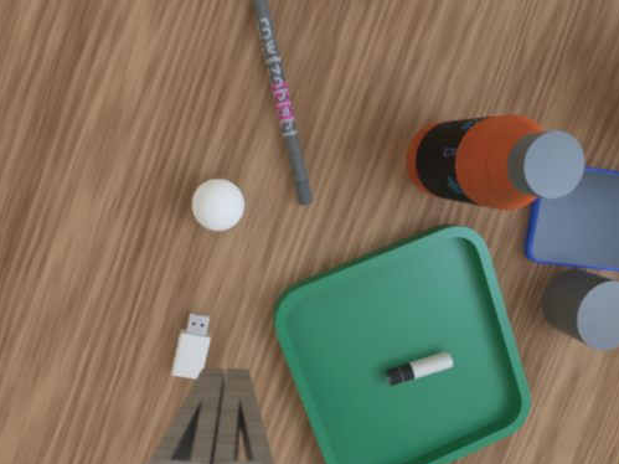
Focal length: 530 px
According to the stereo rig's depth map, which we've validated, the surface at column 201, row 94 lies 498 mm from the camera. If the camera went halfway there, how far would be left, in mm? 249 mm
